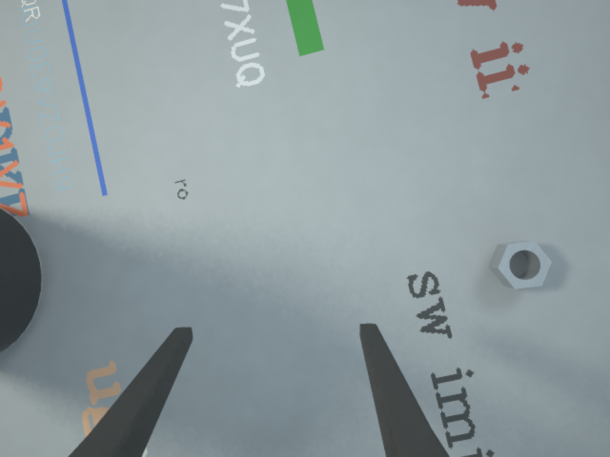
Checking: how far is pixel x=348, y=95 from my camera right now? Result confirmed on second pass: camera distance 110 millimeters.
The camera is 110 millimeters from pixel x=348, y=95.

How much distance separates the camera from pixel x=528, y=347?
104 millimeters from the camera.

